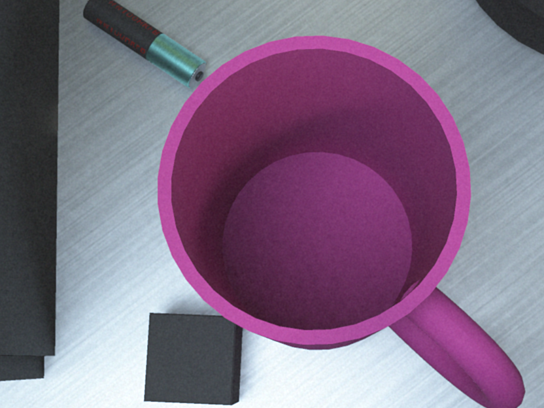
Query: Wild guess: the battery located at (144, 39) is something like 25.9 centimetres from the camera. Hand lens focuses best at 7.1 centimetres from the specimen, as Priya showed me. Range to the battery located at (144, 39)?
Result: Approx. 32.8 centimetres.
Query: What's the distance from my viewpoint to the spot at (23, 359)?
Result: Approx. 30.1 centimetres.
